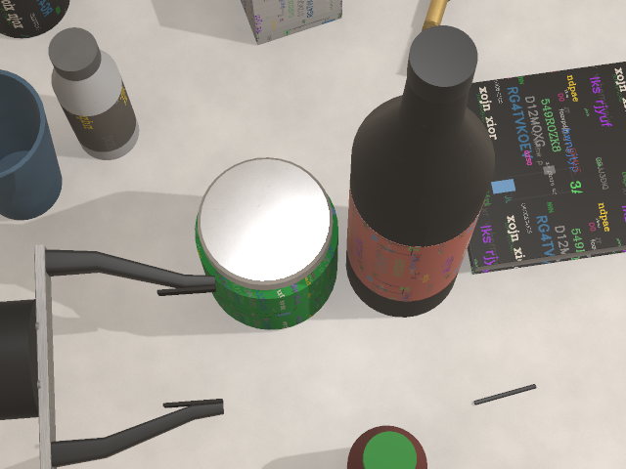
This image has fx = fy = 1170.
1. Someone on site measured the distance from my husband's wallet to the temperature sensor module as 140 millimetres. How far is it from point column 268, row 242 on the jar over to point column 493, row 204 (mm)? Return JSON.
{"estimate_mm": 178}
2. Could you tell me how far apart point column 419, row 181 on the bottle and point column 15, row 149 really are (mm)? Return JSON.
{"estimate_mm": 352}
